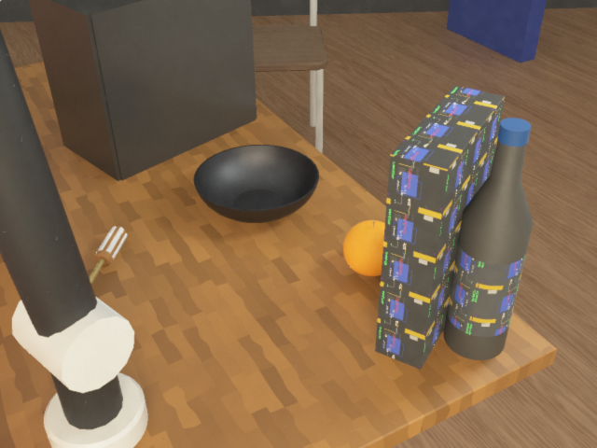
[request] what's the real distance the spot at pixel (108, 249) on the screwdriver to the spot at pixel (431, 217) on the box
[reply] Close to 19.6 inches.
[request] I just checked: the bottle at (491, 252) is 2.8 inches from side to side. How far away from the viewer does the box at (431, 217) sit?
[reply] That's 27.1 inches.
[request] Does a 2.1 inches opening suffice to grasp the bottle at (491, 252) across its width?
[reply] nope
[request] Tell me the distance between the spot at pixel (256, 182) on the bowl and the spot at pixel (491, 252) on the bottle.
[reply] Straight line: 19.9 inches.
